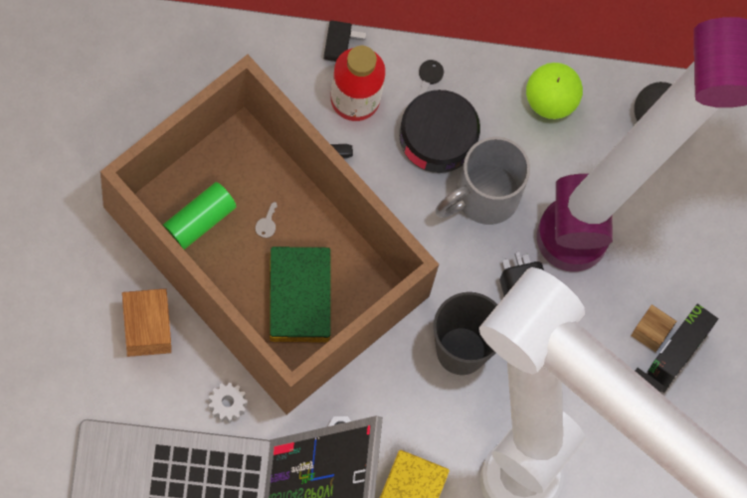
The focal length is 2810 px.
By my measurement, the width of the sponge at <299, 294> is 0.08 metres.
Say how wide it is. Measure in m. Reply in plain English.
Measured across, the sponge at <299, 294> comes to 0.08 metres.

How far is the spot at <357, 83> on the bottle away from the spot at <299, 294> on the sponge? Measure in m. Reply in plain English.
Measured point to point, the spot at <357, 83> on the bottle and the spot at <299, 294> on the sponge are 0.29 metres apart.

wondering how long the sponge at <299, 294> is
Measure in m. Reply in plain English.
Along its longest axis, the sponge at <299, 294> measures 0.13 metres.

